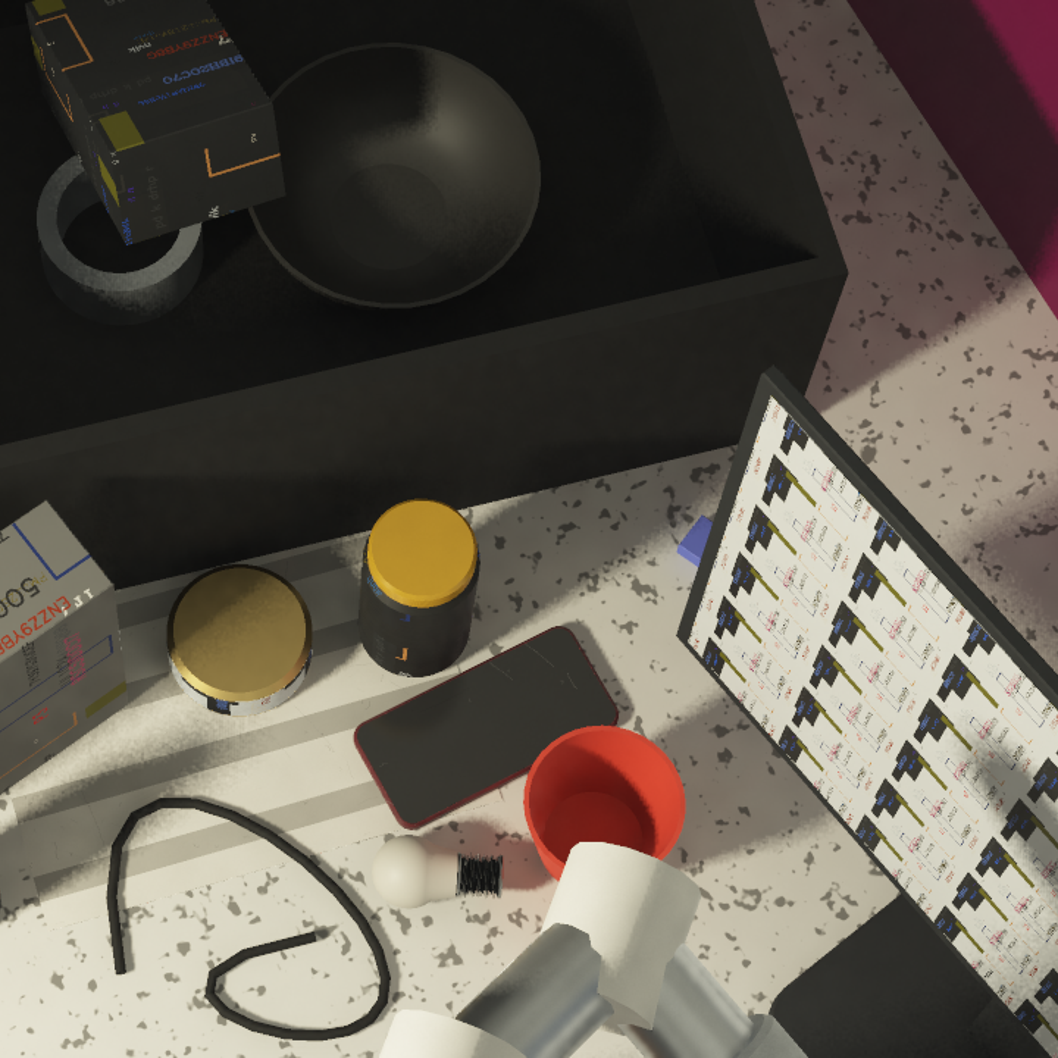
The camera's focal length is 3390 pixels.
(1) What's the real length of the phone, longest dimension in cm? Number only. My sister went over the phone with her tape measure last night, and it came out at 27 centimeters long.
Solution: 27
